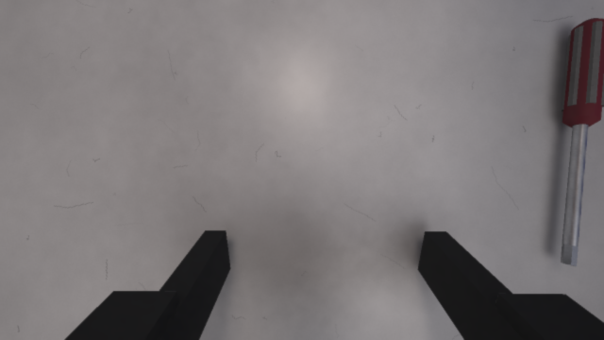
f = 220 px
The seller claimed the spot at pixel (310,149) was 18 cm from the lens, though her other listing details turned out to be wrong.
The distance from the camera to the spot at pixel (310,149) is 13 cm.
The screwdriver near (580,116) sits 12 cm from the camera.
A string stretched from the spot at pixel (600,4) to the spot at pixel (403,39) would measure 12 cm.
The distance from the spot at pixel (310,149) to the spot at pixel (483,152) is 10 cm.
